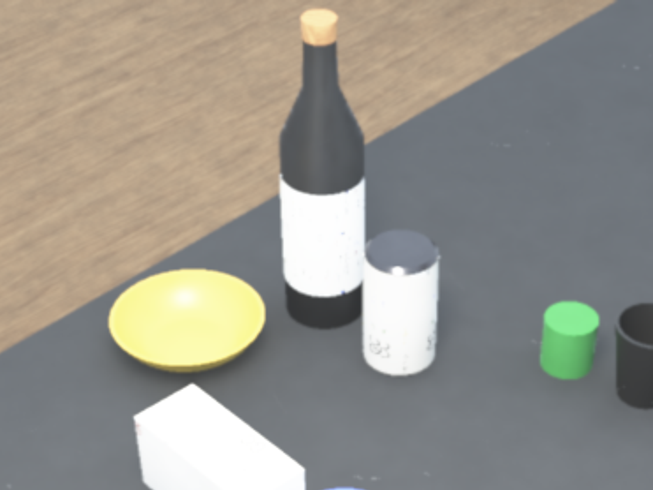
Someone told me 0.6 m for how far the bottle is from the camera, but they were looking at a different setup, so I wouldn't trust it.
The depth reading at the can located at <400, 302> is 1.3 m.
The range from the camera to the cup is 1.3 m.
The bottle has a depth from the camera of 1.3 m.
